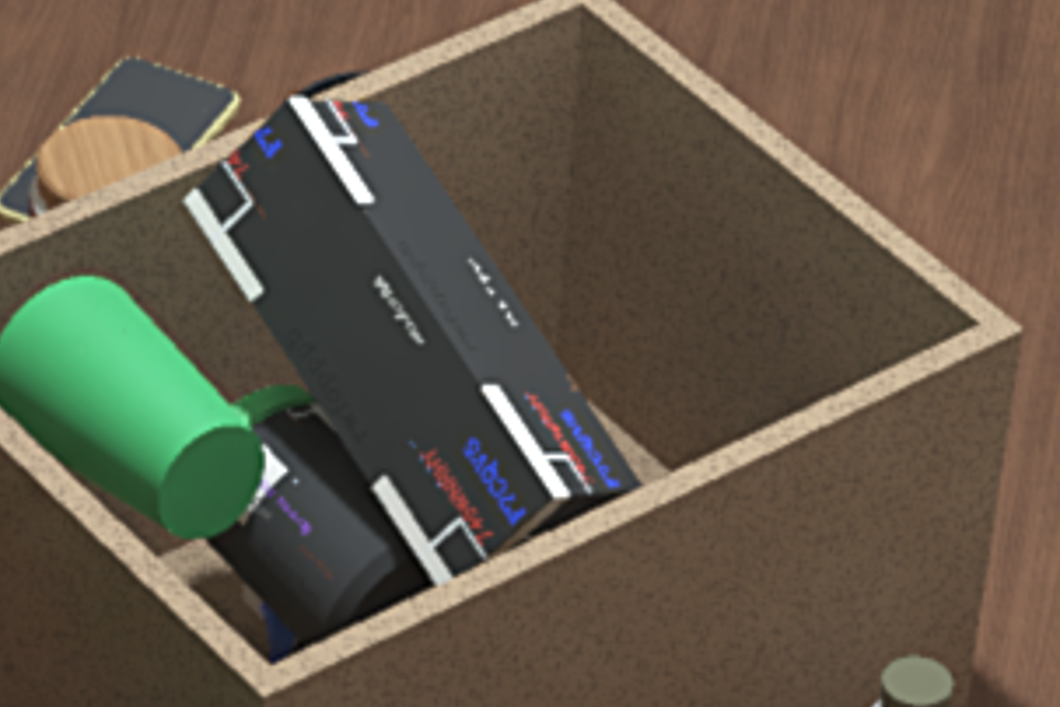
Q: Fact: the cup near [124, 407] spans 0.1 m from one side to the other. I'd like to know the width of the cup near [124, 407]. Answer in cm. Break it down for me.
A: Real size ≈ 10.0 cm (from the question)
So the width is 10.0 cm.
